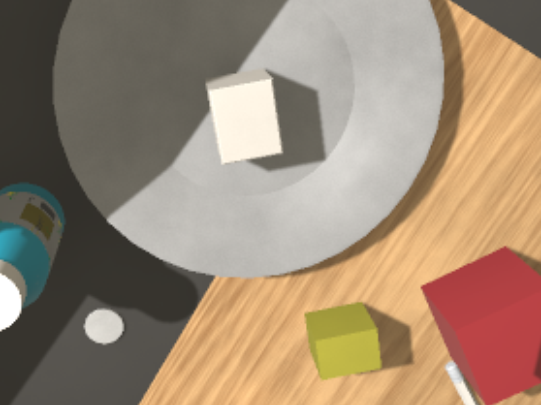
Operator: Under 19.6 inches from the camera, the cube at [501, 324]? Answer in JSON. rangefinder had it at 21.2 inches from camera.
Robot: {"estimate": false}
